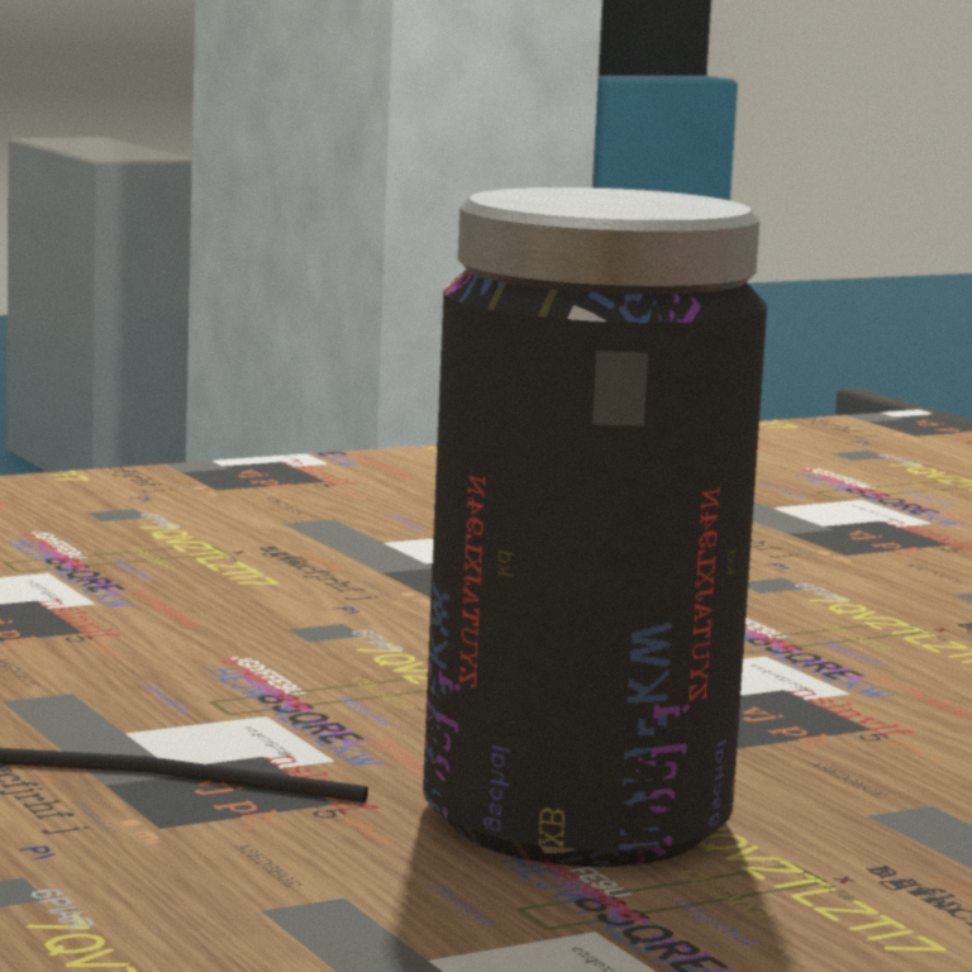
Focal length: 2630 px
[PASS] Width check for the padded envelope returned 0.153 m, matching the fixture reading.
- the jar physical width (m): 0.067
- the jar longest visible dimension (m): 0.144
